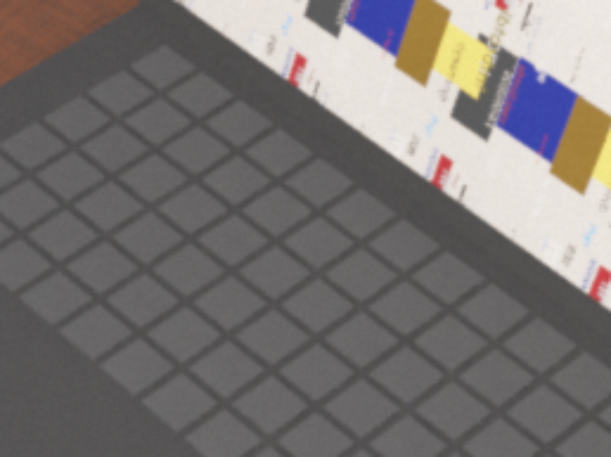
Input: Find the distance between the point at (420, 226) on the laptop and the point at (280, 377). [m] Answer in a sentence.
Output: Measured in 3D, the distance from the point at (420, 226) on the laptop to the point at (280, 377) is 0.078 m.
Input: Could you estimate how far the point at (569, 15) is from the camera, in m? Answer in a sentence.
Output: The camera is separated from the point at (569, 15) by 0.713 m.
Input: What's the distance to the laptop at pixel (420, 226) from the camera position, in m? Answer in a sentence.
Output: The range from the camera to the laptop at pixel (420, 226) is 0.762 m.
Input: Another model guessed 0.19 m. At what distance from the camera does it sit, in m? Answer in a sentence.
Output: The laptop at pixel (420, 226) sits 0.762 m from the camera.
